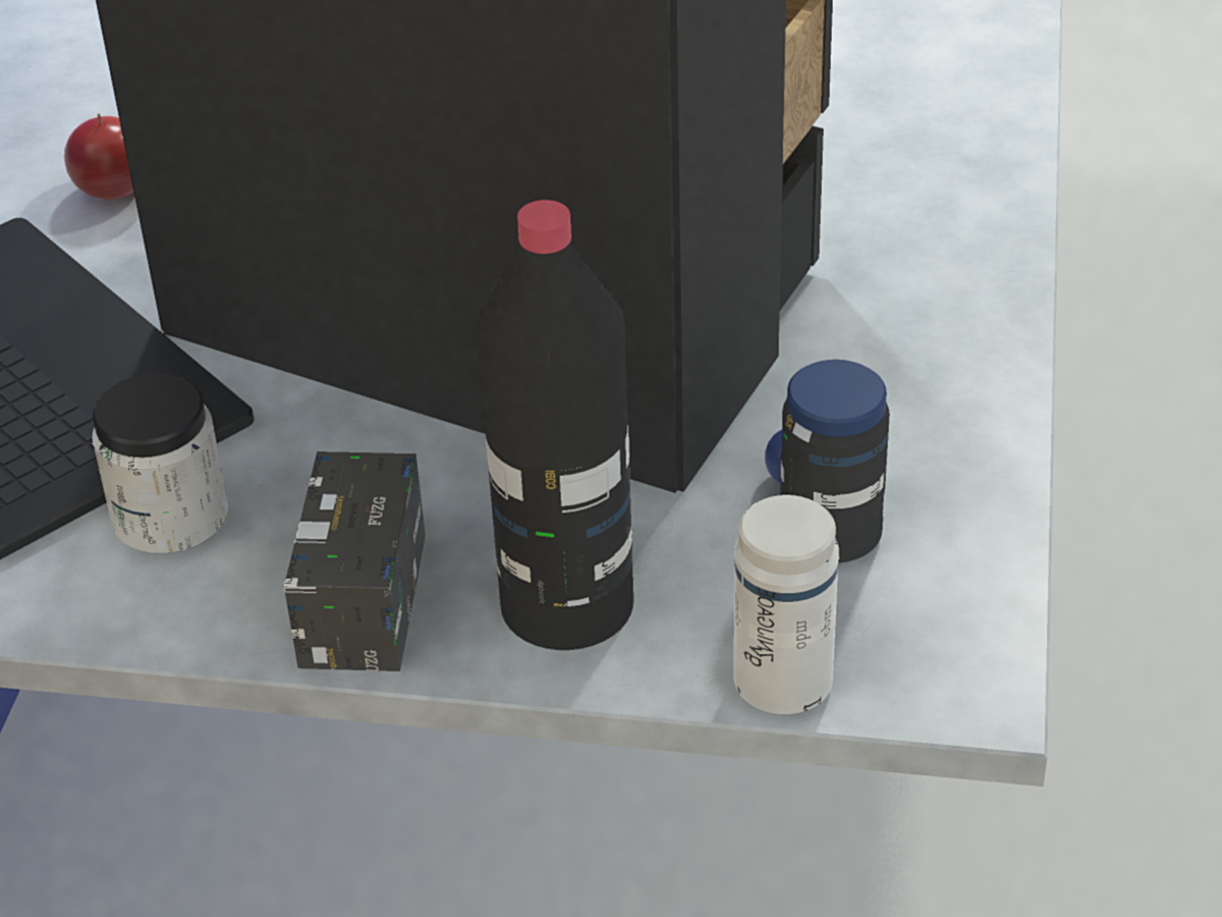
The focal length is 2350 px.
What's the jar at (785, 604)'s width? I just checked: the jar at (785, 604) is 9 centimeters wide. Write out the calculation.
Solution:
True size ≈ 9.0 cm (from the question)
So the width is 9.0 cm.
